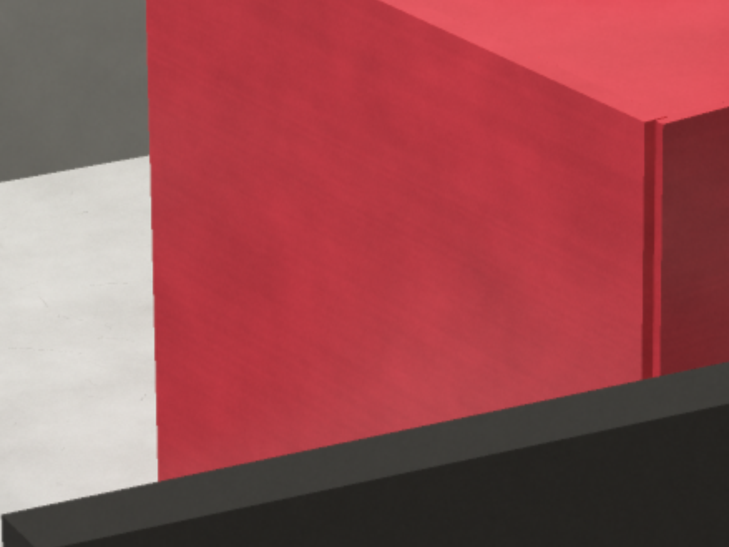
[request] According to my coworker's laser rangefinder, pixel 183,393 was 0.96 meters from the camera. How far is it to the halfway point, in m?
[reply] 0.48 meters
